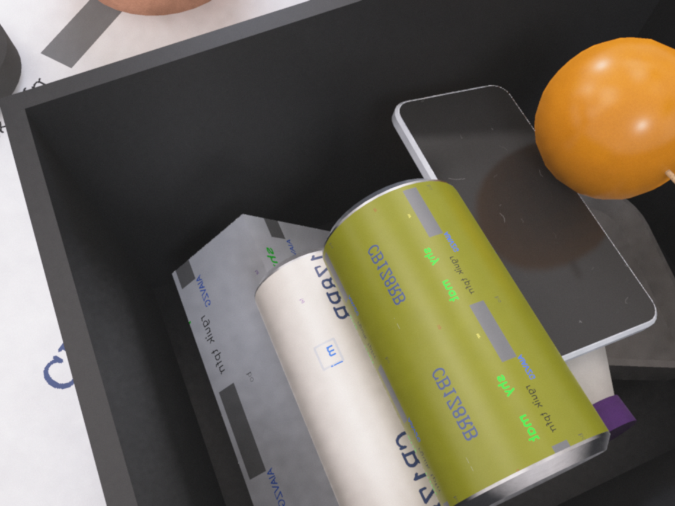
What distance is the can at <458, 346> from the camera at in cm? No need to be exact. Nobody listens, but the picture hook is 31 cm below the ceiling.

22

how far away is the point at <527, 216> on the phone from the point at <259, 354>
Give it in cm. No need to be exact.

16

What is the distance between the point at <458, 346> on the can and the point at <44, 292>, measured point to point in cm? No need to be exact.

35

